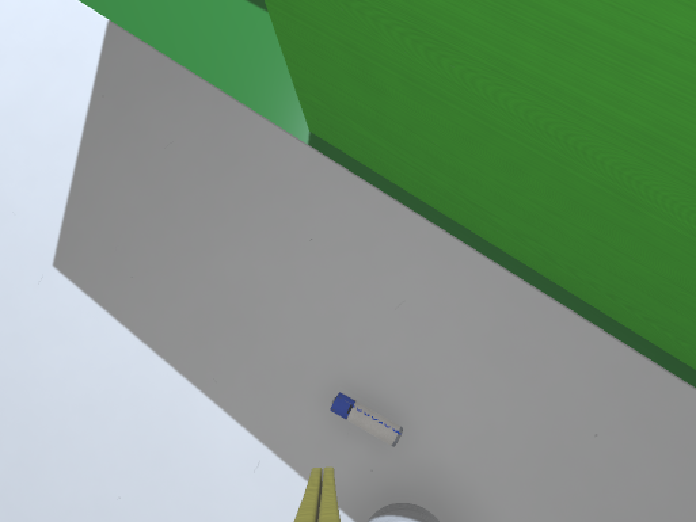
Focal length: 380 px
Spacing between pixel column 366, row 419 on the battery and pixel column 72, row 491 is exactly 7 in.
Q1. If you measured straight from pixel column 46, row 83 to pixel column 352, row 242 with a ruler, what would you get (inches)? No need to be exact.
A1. The 3D distance between pixel column 46, row 83 and pixel column 352, row 242 comes to 10 in.

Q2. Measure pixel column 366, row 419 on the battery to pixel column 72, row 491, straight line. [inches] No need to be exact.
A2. The direct distance between pixel column 366, row 419 on the battery and pixel column 72, row 491 works out to 7 in.

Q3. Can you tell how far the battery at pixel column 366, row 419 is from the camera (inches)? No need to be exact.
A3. The camera sees the battery at pixel column 366, row 419 at a depth of 8 in.

